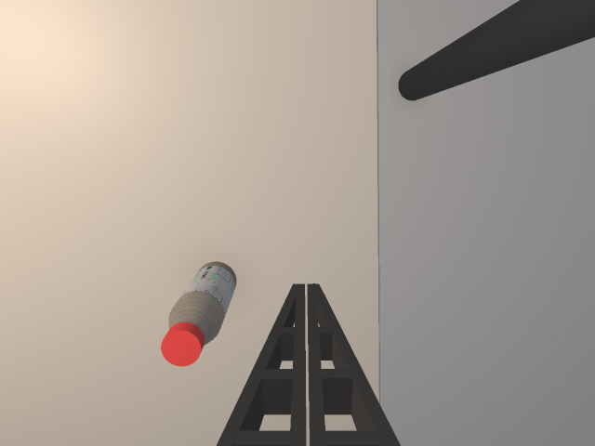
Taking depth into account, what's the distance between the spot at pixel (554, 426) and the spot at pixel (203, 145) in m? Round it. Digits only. 1.64
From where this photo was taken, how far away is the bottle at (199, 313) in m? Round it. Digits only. 0.31
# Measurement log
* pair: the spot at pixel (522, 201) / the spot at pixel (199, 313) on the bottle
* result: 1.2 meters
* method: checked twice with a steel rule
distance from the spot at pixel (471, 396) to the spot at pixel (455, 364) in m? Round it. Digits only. 0.14
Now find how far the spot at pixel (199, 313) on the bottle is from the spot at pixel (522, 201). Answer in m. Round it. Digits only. 1.2
